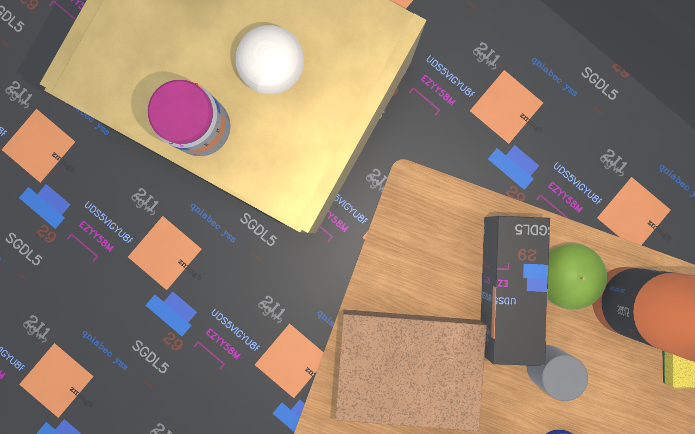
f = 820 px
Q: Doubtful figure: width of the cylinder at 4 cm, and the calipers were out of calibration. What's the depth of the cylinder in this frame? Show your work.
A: True span ≈ 5.7 cm
Edges: (545, 362), (583, 392)
Apparent span = √((583 − 545)² + (392 − 362)²) = 48 px
Depth = focal length × true span / apparent span = 820 × 5.7 / 48 = 97.4 cm
